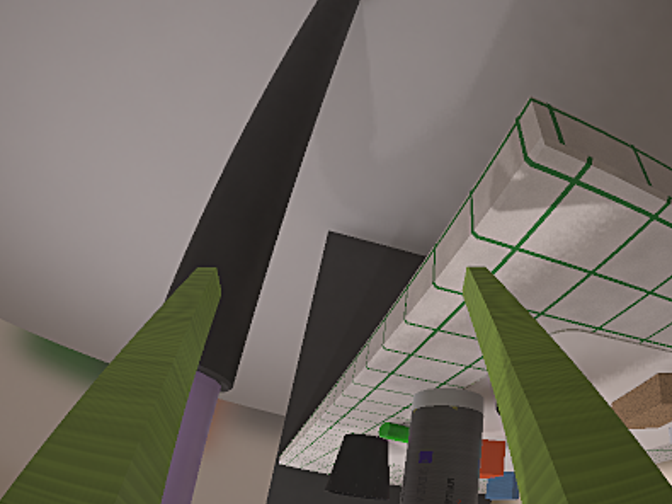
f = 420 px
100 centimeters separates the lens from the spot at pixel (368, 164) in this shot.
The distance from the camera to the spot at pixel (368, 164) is 100 centimeters.
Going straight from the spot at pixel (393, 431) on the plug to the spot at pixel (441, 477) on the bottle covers 12 centimeters.
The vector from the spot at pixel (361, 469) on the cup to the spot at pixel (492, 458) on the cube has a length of 12.6 centimeters.
